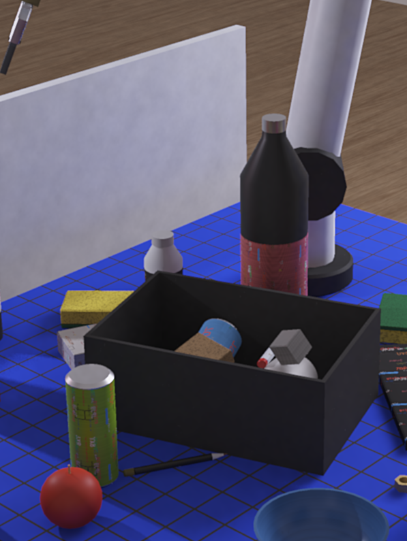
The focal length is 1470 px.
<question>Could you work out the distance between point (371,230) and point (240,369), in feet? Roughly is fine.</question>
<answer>2</answer>
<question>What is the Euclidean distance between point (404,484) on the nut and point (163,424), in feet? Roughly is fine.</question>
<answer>1</answer>
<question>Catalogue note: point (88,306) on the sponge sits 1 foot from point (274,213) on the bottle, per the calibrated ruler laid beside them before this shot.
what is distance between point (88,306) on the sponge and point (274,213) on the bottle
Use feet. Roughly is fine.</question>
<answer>1</answer>
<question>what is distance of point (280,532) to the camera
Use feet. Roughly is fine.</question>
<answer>5</answer>
